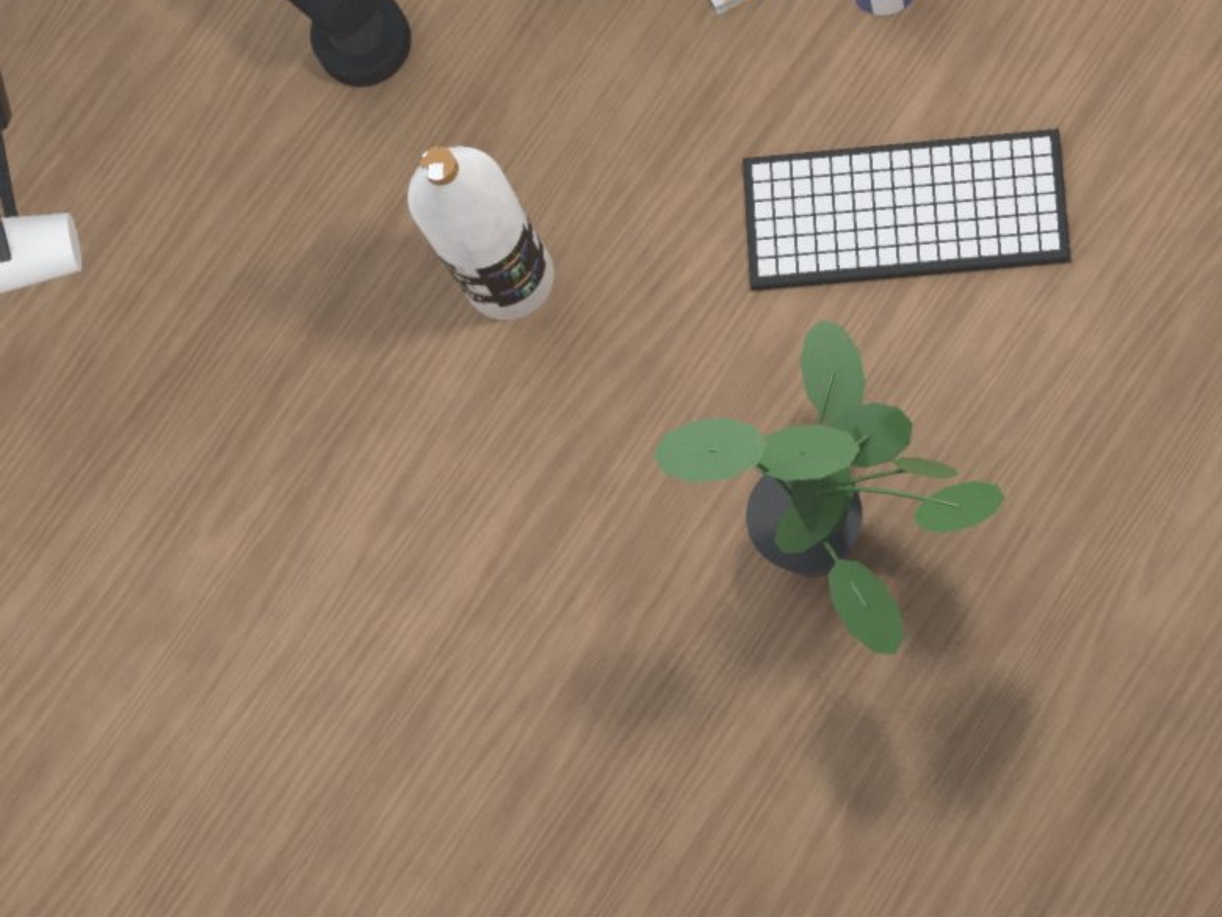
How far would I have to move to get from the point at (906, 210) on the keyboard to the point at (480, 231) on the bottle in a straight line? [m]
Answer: approximately 0.43 m
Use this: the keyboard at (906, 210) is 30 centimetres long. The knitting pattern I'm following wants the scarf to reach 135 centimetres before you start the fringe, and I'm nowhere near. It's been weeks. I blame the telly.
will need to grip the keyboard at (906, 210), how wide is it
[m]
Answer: approximately 0.13 m
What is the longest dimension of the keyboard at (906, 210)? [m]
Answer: 0.3 m
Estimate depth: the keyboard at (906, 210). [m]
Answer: approximately 2.79 m
